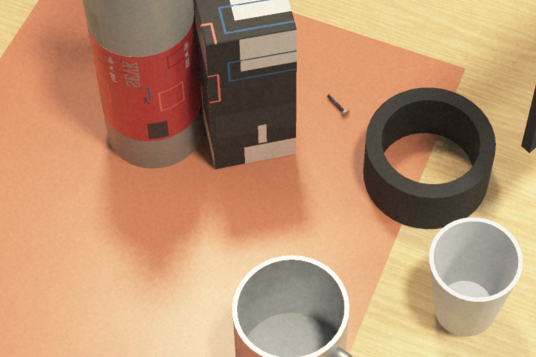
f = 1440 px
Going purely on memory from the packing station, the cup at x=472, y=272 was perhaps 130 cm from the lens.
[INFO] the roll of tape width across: 9.7 cm.
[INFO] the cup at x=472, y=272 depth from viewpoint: 107.6 cm.
